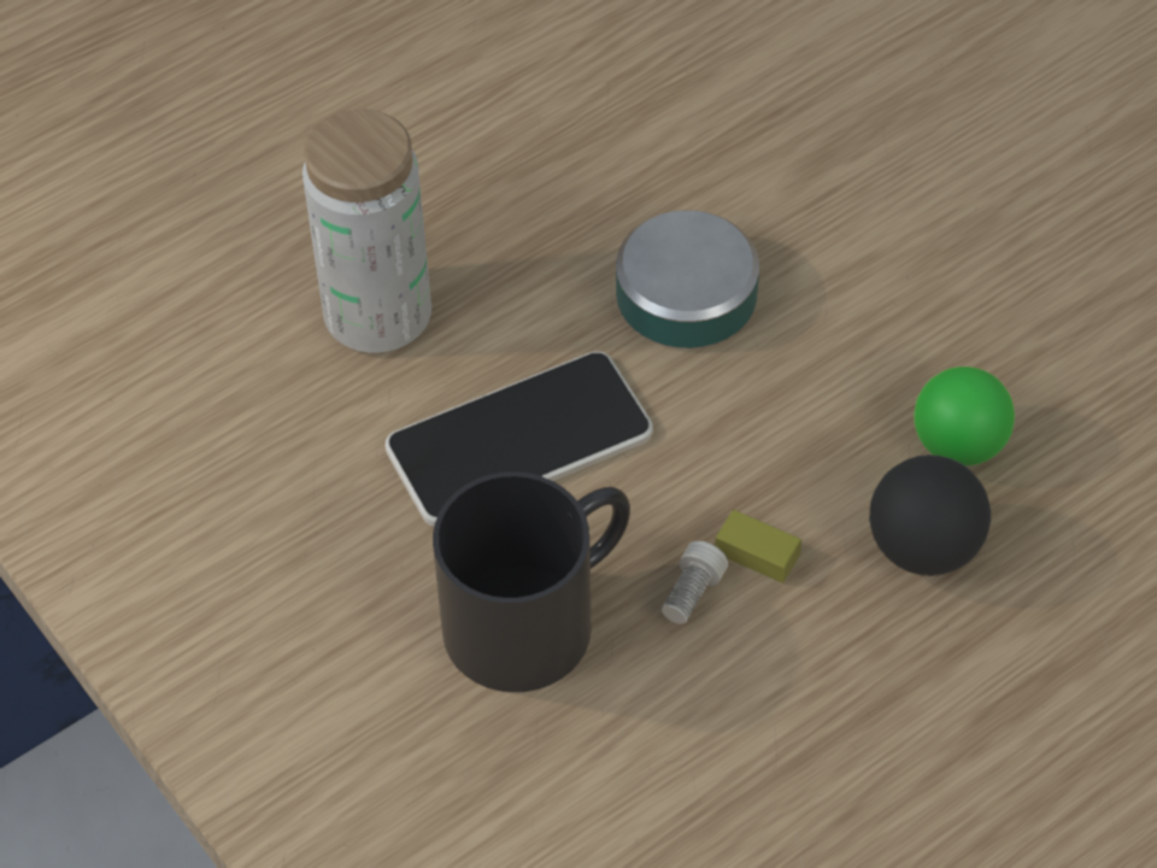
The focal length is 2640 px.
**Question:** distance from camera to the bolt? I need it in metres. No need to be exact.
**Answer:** About 1.5 m.

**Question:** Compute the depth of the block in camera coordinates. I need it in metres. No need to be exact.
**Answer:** About 1.5 m.

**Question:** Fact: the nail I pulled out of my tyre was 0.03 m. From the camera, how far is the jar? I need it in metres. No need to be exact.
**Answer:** About 1.5 m.

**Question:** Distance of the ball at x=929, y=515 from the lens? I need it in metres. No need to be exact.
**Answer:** About 1.4 m.

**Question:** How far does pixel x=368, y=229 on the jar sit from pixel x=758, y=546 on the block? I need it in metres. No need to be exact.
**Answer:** About 0.3 m.

